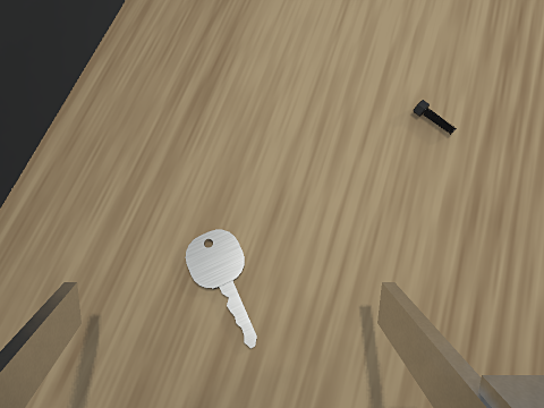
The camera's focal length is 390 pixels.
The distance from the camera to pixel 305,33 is 0.209 meters.
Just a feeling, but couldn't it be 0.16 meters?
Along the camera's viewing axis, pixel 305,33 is 0.209 meters out.
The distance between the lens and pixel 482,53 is 0.202 meters.
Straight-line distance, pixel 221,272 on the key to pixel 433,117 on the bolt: 0.118 meters.
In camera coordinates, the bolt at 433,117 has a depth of 0.184 meters.
